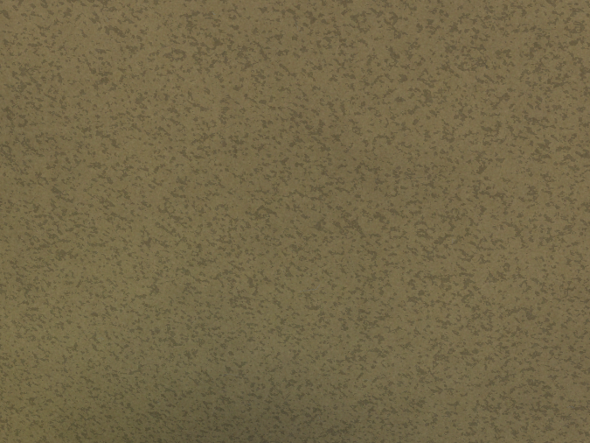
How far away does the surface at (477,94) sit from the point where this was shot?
Roughly 31.9 centimeters from the viewpoint.
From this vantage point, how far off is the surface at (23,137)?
35.1 centimeters.
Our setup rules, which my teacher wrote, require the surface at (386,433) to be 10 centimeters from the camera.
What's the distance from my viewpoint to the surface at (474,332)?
Depth: 35.4 centimeters.
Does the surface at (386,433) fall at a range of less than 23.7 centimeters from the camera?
Nope
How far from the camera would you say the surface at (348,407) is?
About 37.6 centimeters.
